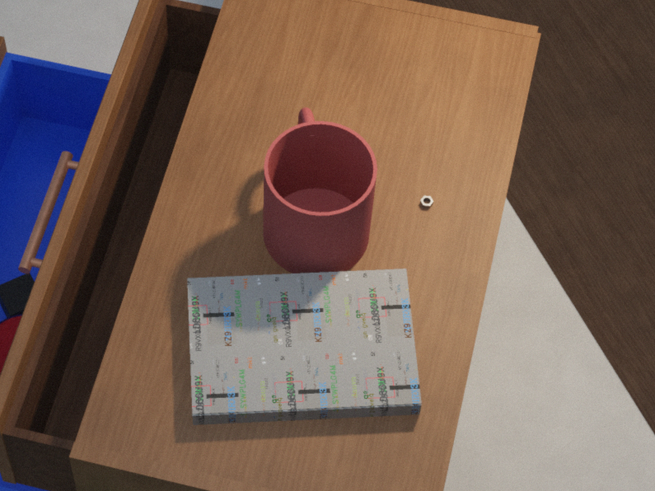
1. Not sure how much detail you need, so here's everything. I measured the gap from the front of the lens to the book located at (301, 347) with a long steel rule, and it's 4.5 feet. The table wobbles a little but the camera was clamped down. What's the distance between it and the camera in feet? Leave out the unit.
4.5
